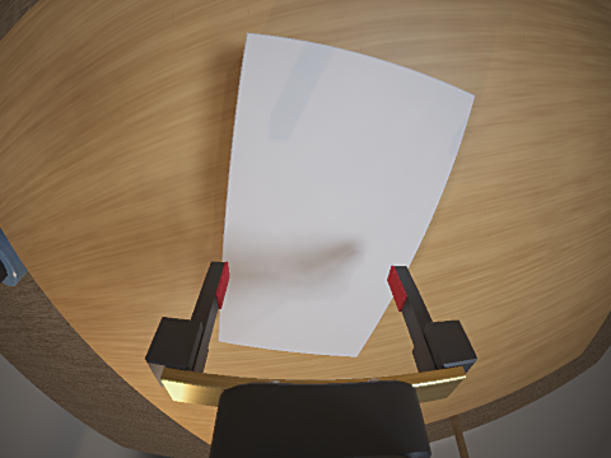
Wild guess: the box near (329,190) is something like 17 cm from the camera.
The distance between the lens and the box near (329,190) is 17.6 cm.
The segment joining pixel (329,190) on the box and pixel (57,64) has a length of 26.4 cm.
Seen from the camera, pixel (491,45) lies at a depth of 17.4 cm.
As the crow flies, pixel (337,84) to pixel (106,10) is 20 cm.
